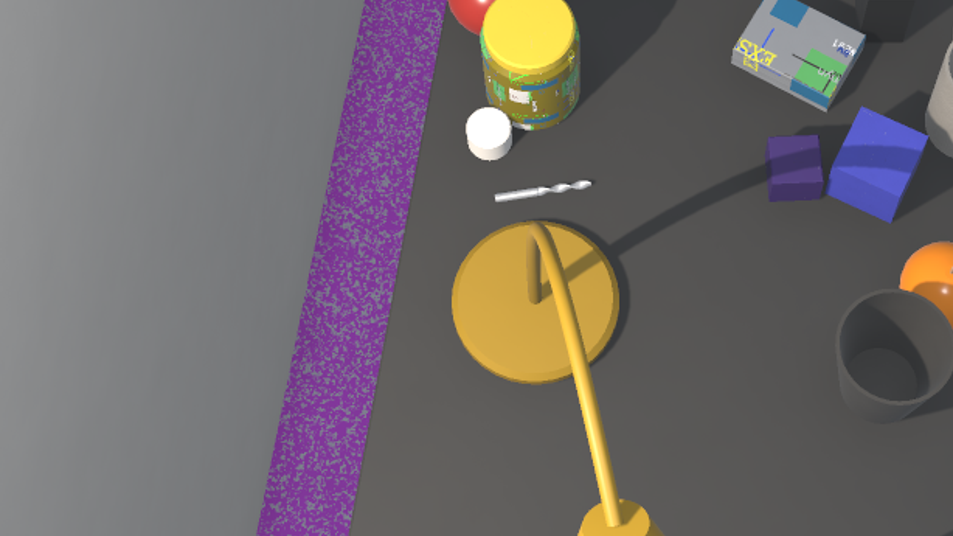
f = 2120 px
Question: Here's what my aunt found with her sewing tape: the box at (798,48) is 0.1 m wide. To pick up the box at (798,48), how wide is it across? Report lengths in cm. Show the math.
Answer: True span = 10.0 cm (as stated)
So the width is 10.0 cm.
